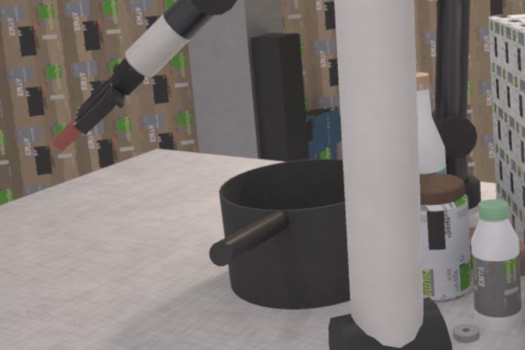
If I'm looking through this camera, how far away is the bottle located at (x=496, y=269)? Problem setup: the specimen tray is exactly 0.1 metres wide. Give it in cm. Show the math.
True size ≈ 4.7 cm
Edges: (472, 266), (519, 264)
Size in the image = √((519 - 472)² + (266 - 264)²) = 47 px
Focal length ≈ 800 px
Depth = focal length · true size / size in the image = 800 · 4.7 / 47 = 80.0 cm
